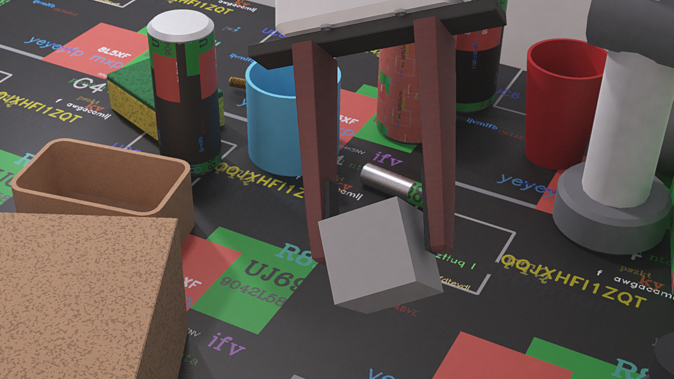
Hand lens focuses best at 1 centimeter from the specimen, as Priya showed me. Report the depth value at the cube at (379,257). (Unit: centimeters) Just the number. 38.8
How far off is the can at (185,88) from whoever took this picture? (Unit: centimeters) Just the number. 79
